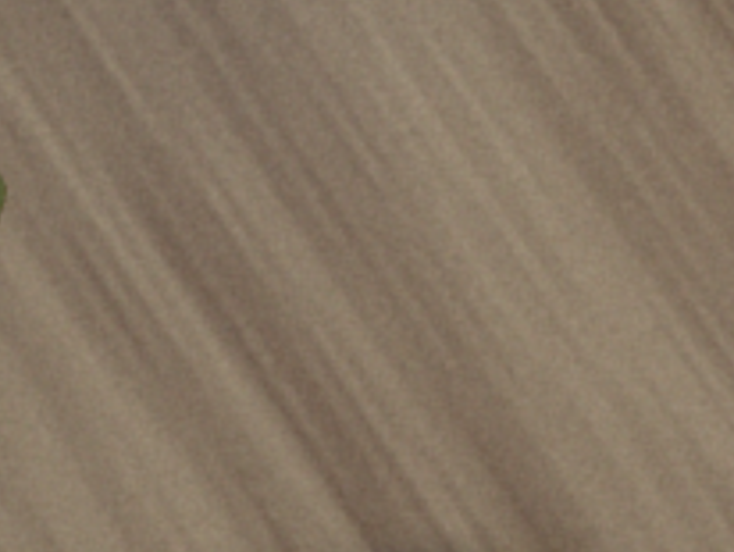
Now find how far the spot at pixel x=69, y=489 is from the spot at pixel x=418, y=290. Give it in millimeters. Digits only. 55
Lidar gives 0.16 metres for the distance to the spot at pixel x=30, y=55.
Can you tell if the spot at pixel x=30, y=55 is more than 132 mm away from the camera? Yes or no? Yes.
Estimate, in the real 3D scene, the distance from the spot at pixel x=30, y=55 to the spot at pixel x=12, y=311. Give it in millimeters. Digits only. 38
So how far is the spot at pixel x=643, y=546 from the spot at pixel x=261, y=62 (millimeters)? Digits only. 92
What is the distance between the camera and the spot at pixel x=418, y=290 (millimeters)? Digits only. 157
